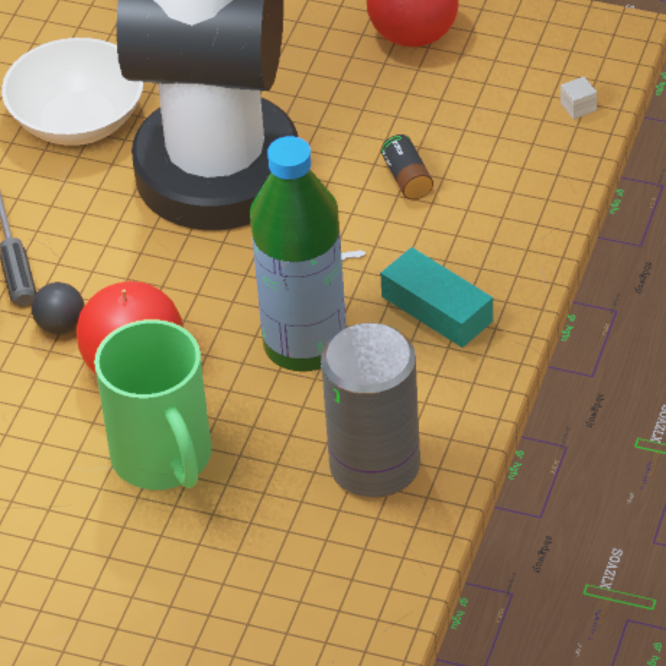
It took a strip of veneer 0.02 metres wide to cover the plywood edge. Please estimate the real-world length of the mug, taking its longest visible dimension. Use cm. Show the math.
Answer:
Distance ≈ 220.7 cm
Endpoints: (142, 320), (163, 488)
Span in pixels = √((163 − 142)² + (488 − 320)²) = 169 px
Focal length ≈ 3080 px
Actual span = distance × span in pixels ÷ focal length = 220.7 × 169 ÷ 3080 = 12.1 cm
